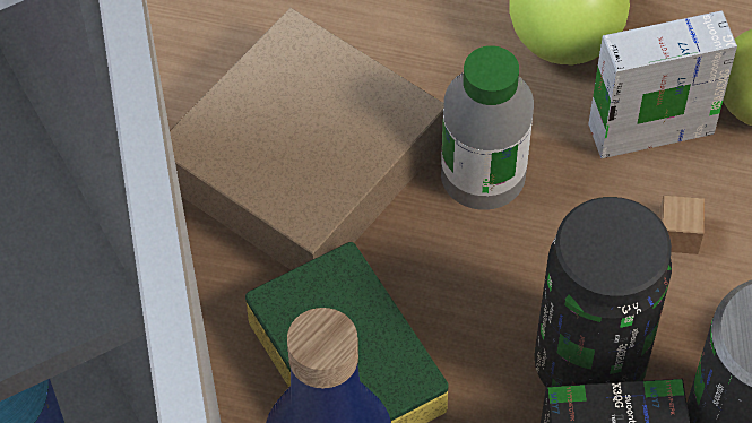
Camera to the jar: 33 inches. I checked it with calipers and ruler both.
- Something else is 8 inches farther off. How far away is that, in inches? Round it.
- 41 inches
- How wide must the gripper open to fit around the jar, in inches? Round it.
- 2 inches
